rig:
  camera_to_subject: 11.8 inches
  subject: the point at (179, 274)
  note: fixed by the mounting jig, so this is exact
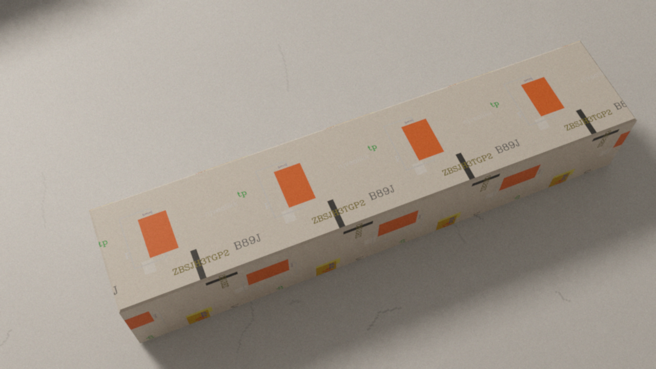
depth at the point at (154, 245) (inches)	12
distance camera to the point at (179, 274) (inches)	11.8
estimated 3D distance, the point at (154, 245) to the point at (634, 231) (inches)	8.2
